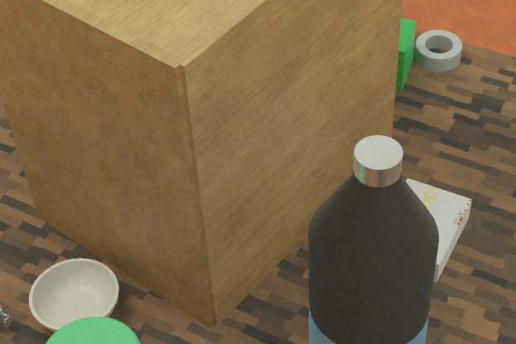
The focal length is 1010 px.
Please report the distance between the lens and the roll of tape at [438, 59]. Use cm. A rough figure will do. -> Looks like 113 cm.
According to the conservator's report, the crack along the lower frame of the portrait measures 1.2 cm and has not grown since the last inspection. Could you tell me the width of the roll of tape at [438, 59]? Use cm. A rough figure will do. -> Around 5 cm across.
